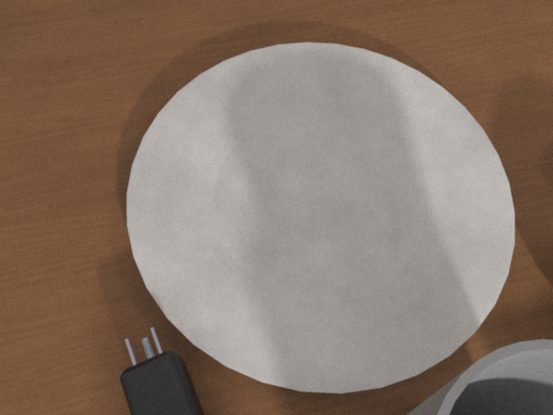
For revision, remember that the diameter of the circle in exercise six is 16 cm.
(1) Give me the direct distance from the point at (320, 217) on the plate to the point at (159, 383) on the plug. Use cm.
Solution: 13
